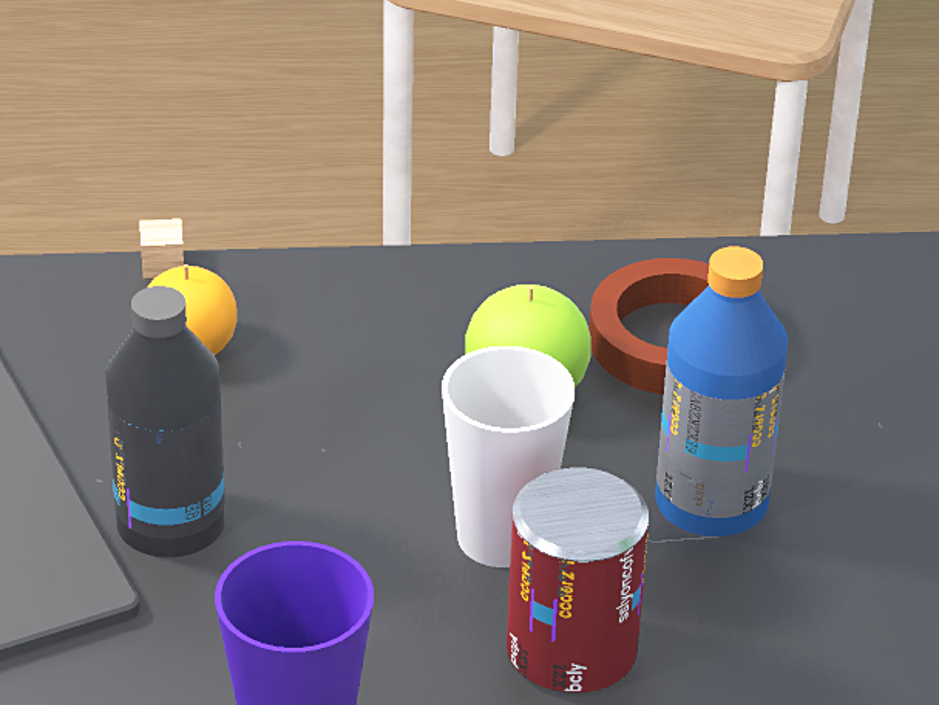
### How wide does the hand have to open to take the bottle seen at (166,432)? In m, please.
My estimate is 0.06m.

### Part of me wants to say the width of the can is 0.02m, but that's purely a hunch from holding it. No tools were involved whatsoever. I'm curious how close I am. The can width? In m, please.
0.07m wide.

